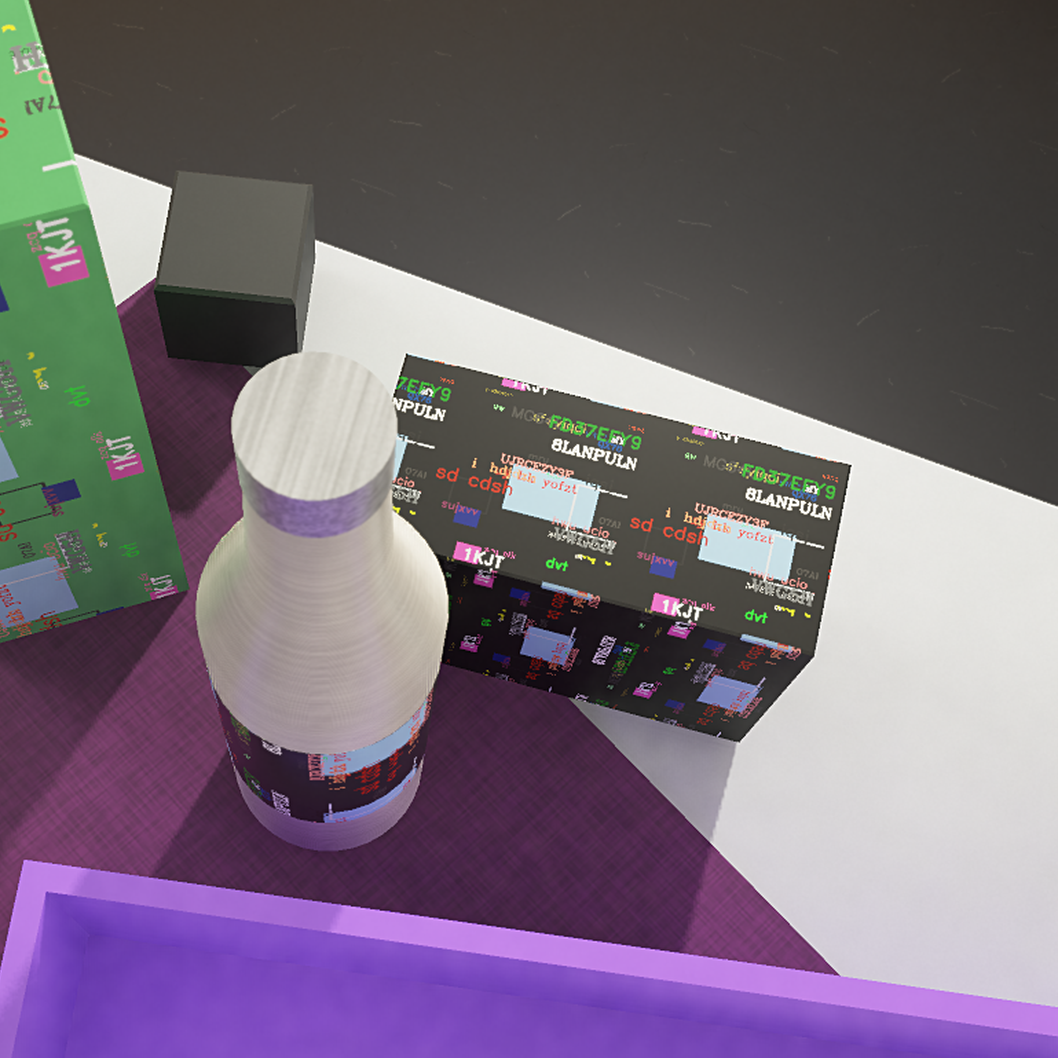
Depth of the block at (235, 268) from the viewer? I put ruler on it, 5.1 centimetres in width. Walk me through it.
Physical size = 5.1 cm (given)
Opposite edges: (158, 262), (311, 278)
Size in pixels = √((311 - 158)² + (278 - 262)²) = 154 px
Focal length ≈ 1560 px
Distance = focal length × physical size / size in pixels = 1560 × 5.1 / 154 = 51.7 cm
